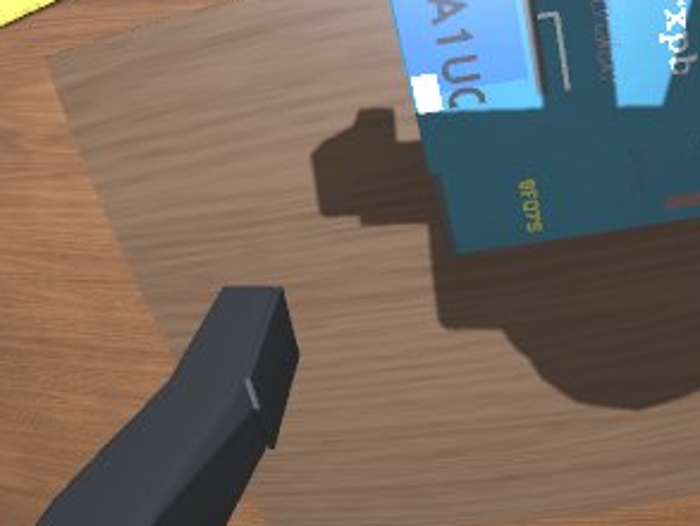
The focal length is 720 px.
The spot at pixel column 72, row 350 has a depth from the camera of 33.8 cm.
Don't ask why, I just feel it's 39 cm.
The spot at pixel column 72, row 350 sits 33.8 cm from the camera.
